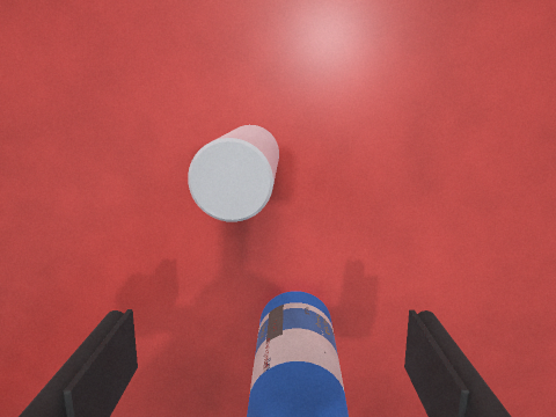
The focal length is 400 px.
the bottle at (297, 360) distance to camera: 18.5 centimeters
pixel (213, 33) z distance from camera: 21.4 centimeters
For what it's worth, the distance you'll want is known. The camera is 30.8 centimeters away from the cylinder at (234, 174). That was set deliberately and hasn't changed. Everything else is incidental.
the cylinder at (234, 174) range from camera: 30.8 centimeters
